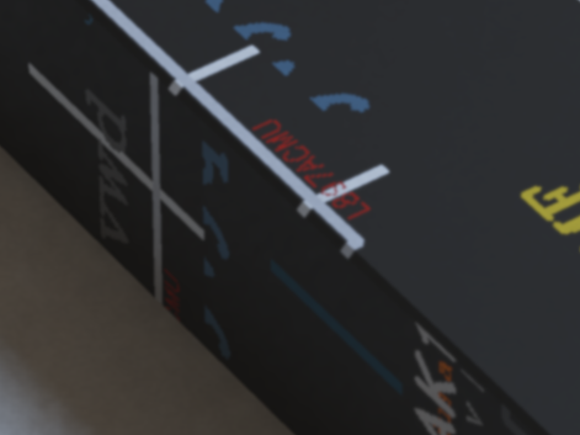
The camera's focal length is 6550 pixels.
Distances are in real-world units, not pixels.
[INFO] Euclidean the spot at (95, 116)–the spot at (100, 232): 1.7 cm
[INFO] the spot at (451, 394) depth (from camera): 67.3 cm
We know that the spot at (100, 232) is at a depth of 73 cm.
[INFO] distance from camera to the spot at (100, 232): 73 cm
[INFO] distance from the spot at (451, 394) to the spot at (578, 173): 3.1 cm
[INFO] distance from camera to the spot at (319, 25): 70.7 cm
